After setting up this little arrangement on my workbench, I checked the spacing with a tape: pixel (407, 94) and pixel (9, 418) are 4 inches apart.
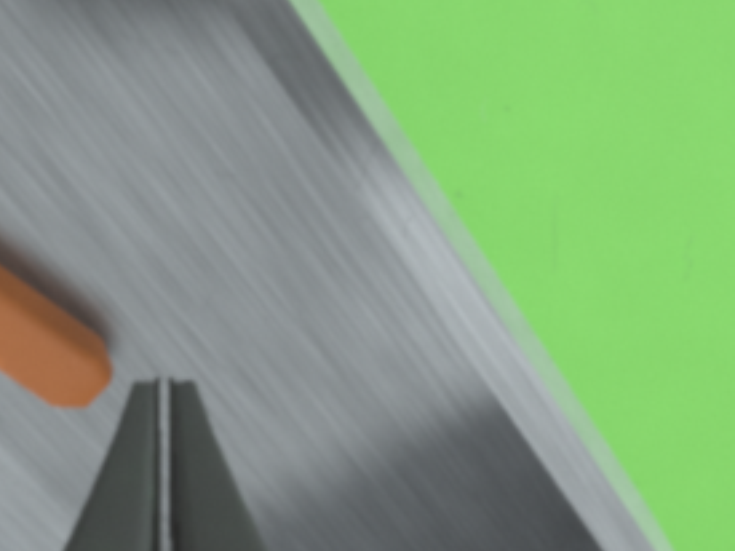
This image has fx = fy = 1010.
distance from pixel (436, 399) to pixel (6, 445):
3 inches
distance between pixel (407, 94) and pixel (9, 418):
4 inches
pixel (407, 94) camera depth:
7 inches
